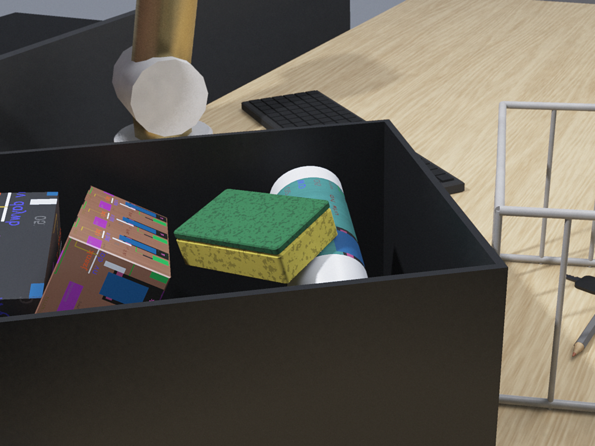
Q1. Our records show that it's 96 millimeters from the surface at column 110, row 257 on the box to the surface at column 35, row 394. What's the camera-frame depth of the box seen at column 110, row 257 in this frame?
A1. Around 597 millimeters.

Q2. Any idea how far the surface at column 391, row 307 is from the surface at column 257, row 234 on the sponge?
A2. Around 144 millimeters.

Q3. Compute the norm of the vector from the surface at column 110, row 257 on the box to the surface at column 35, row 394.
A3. 96 millimeters.

